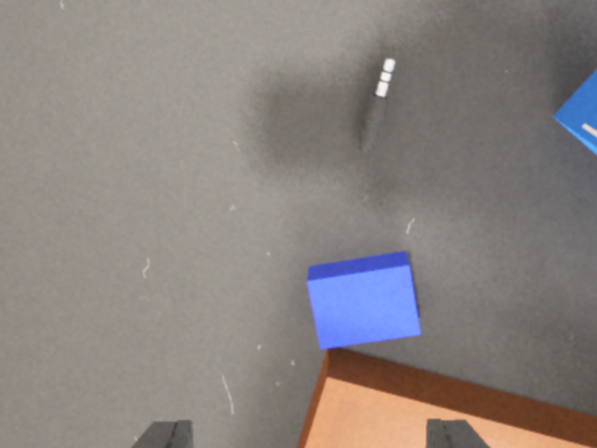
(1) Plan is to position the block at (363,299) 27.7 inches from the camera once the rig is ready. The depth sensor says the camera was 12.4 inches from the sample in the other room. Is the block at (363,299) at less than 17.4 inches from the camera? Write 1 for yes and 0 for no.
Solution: 1
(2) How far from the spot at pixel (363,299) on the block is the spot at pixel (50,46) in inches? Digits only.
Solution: 5.9
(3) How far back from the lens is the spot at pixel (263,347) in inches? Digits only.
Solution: 12.5
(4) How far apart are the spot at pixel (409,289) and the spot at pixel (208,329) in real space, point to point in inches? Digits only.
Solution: 3.3
